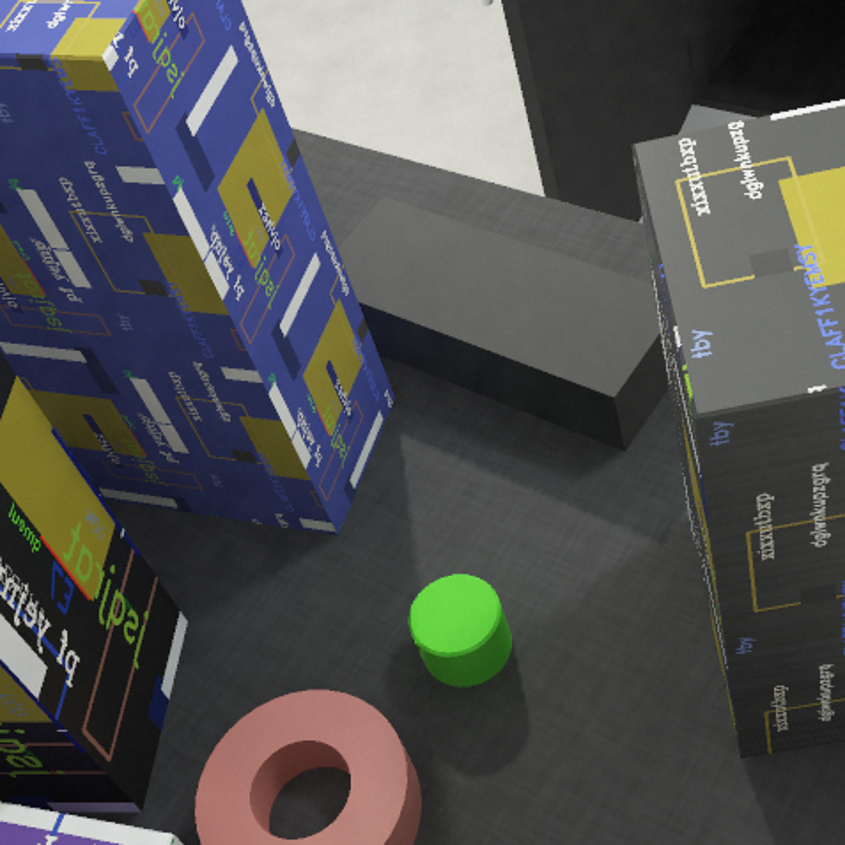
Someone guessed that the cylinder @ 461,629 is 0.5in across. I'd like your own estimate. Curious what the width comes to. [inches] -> 1.1
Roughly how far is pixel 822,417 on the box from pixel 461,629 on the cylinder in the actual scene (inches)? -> 7.1
